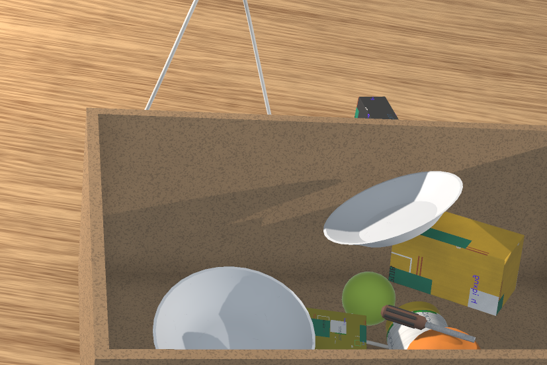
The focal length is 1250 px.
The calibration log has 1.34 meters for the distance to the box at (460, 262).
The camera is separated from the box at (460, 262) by 1.34 meters.
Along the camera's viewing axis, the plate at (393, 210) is 1.39 meters out.
